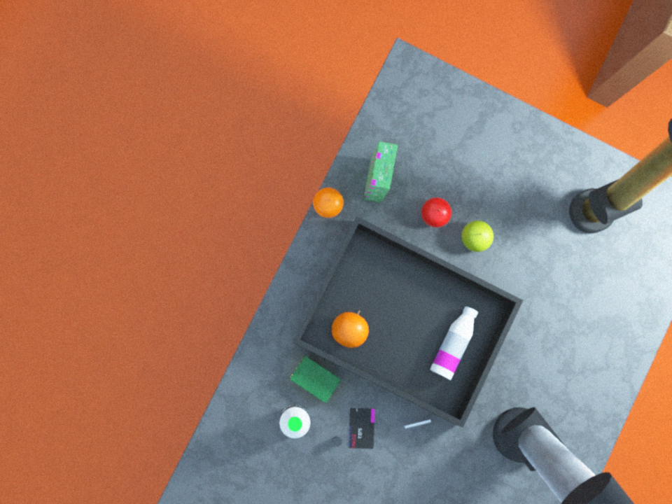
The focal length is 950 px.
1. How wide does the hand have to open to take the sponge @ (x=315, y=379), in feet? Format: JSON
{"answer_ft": 0.2}
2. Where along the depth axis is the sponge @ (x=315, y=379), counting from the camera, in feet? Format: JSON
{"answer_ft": 6.7}
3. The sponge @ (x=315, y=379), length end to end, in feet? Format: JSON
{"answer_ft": 0.3}
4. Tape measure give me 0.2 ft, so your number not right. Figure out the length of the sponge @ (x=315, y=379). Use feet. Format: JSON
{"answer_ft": 0.2}
